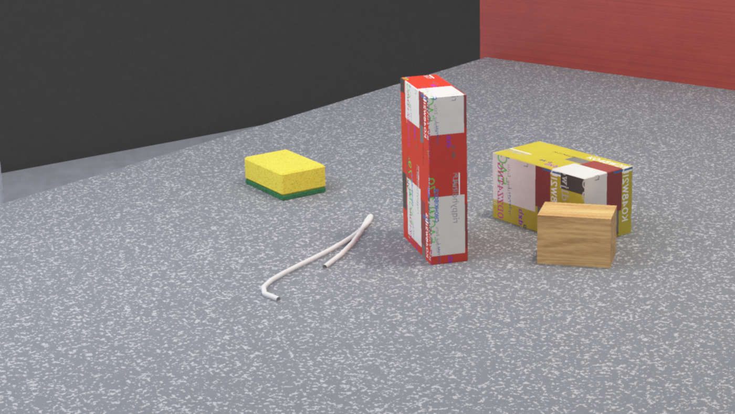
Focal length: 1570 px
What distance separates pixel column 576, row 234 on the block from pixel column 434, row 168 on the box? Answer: approximately 0.5 feet
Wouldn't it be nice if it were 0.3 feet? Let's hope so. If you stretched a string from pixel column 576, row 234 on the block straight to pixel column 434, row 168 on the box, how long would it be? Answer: approximately 0.5 feet
